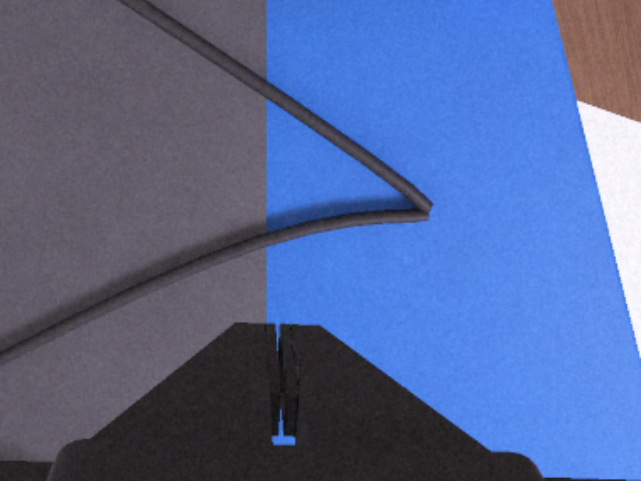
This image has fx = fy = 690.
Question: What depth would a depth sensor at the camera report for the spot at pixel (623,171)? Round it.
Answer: 124 cm

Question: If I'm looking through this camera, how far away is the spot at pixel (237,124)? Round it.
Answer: 25 cm

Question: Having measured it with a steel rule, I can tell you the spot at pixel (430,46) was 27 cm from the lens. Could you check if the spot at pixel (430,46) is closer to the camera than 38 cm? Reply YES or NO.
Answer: YES

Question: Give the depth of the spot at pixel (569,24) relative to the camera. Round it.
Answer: 111 cm

